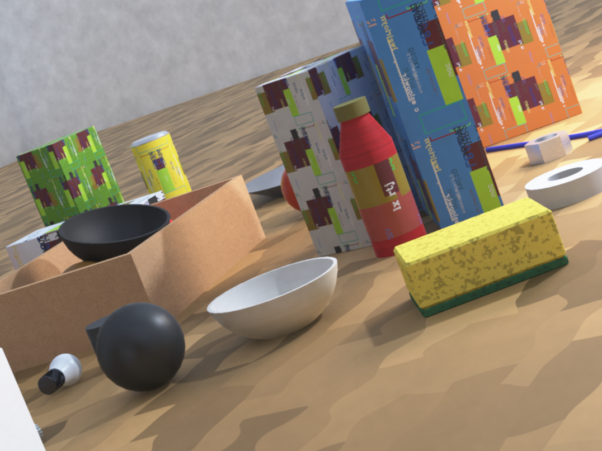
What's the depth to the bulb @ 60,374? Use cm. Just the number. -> 108.9
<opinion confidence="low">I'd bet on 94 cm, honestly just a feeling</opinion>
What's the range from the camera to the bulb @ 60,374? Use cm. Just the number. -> 108.9
